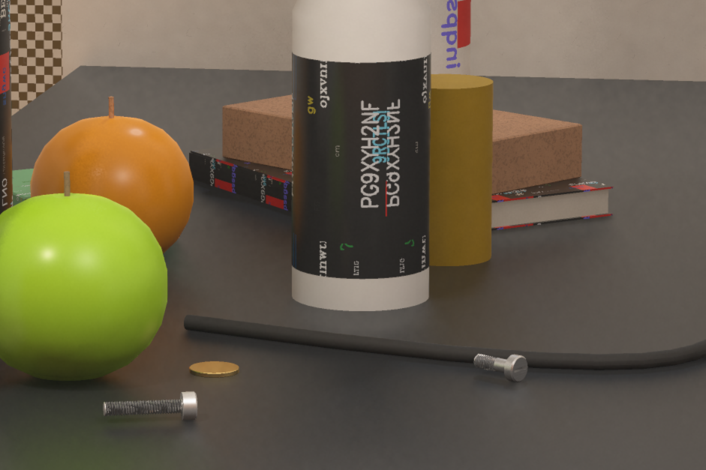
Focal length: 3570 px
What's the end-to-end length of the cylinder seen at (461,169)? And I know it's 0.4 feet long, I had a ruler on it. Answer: From what you told me, 0.4 feet.
